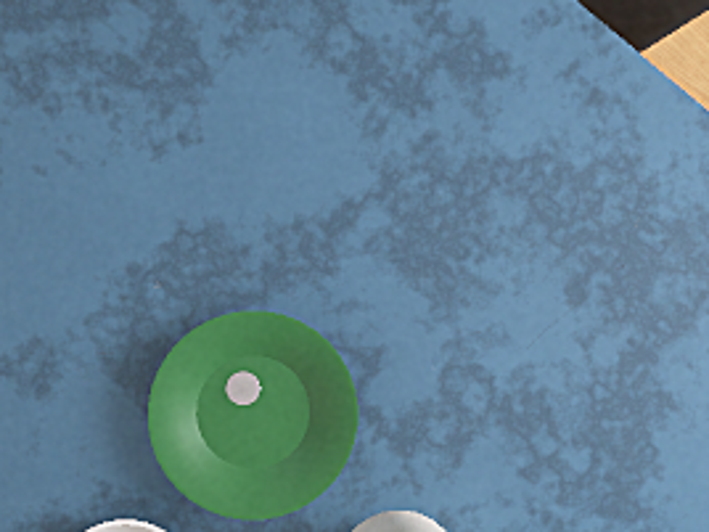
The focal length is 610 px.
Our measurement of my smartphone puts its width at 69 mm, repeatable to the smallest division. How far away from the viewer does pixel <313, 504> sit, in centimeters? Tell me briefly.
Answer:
Approximately 41.6 cm.
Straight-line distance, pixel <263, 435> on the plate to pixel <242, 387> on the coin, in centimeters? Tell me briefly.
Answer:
Around 3.7 cm.
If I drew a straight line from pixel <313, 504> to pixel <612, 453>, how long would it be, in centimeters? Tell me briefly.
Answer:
Just about 22 cm.
